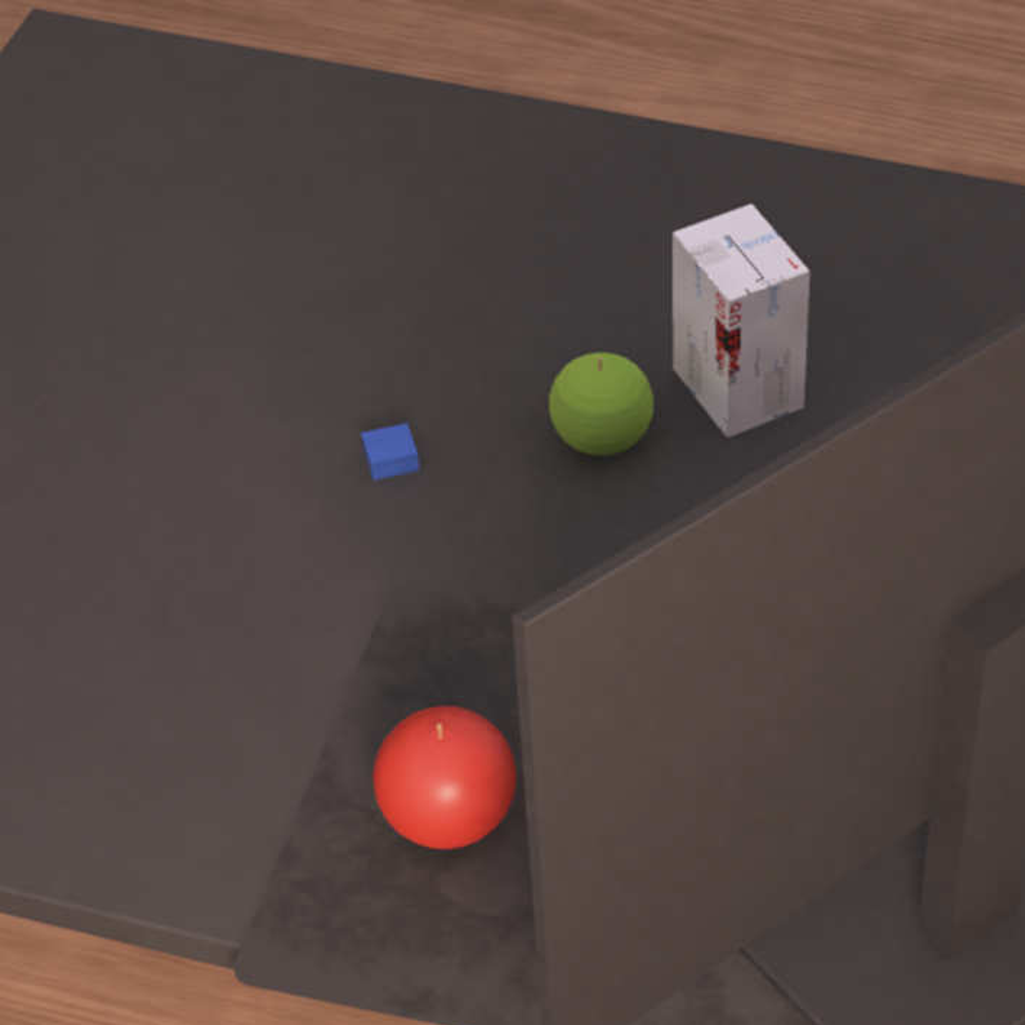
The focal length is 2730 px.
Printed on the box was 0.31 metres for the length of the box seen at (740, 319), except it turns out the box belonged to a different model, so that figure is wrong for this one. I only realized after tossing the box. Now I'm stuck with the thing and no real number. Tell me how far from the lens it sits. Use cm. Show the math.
True size ~ 14.9 cm
Edges: (741, 208), (741, 431)
Size in the image = 431 - 208 = 223 px
Distance = focal length * true size / size in the image = 2730 * 14.9 / 223 = 182.4 cm
